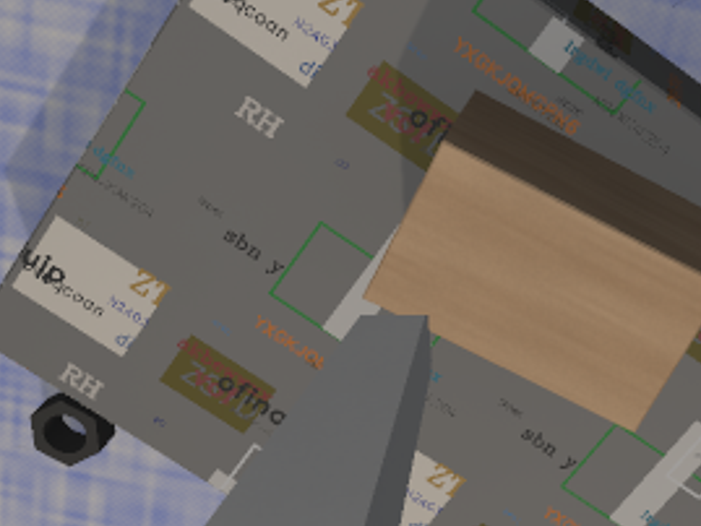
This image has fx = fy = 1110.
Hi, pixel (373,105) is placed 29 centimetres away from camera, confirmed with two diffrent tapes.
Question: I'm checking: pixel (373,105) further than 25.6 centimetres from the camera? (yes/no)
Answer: yes

